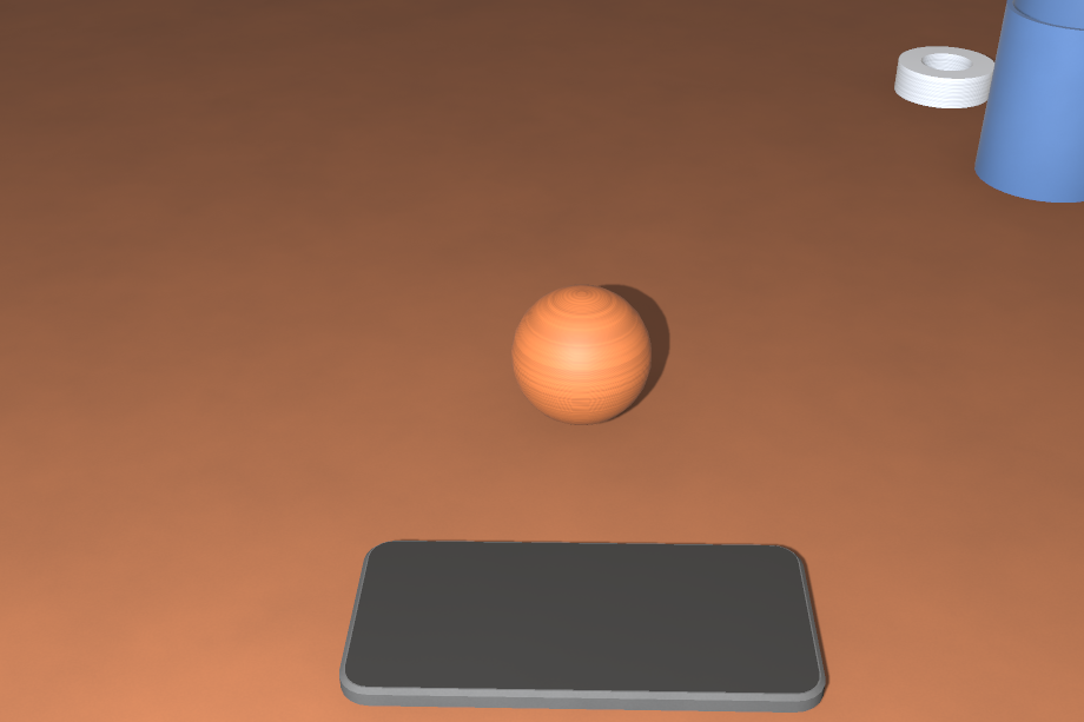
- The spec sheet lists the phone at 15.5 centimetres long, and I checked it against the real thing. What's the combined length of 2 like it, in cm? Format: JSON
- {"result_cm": 31}
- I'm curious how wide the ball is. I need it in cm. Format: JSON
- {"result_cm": 5.5}
